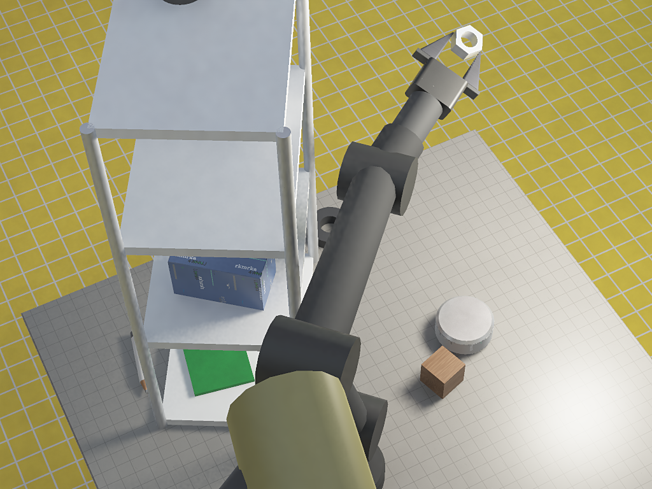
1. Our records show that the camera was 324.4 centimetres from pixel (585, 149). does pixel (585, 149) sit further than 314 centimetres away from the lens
yes
